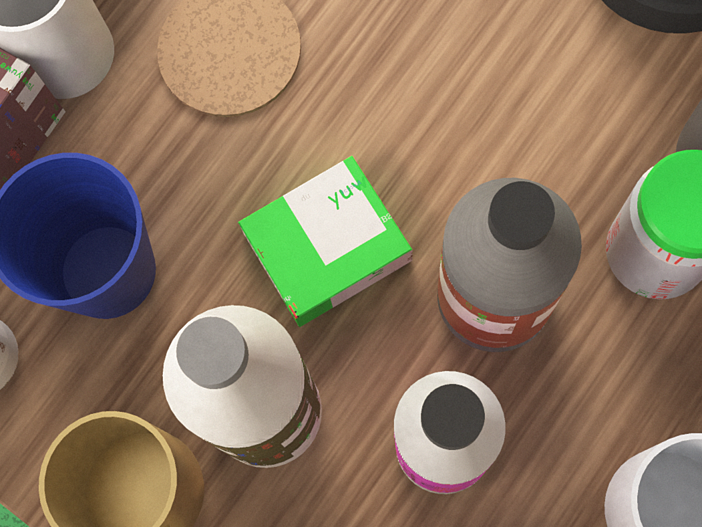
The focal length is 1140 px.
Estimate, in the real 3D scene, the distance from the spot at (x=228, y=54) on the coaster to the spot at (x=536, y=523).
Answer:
35.3 centimetres
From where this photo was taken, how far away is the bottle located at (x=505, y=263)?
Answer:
55.3 centimetres
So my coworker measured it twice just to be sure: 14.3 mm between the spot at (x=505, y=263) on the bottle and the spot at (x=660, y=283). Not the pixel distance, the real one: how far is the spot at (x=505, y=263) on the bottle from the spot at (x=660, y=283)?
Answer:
It looks closer to 14.3 centimetres, so I'd double-check that 14.3 mm.
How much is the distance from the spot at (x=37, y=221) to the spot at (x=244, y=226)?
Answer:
12.3 centimetres
